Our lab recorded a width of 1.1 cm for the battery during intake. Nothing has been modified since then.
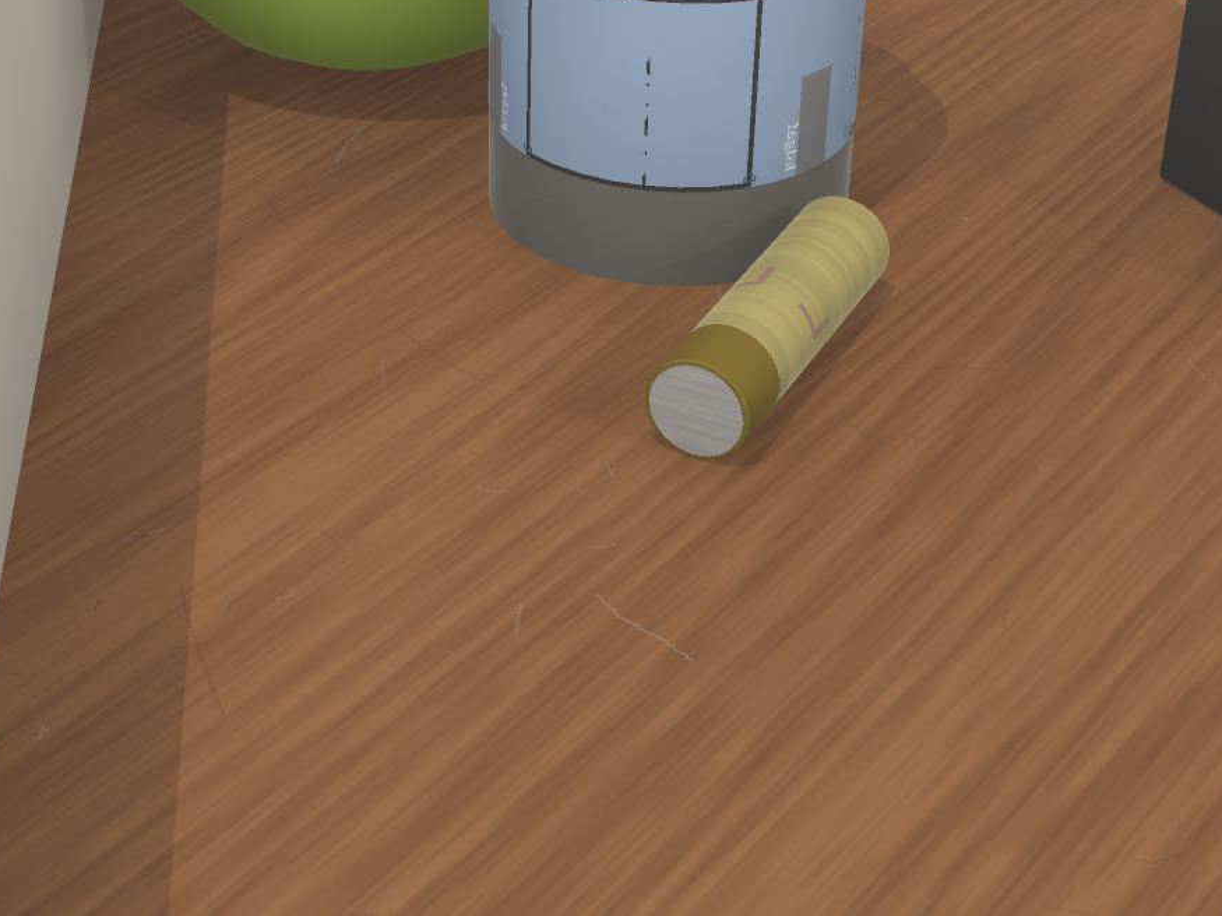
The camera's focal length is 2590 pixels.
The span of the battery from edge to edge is 1.1 cm.
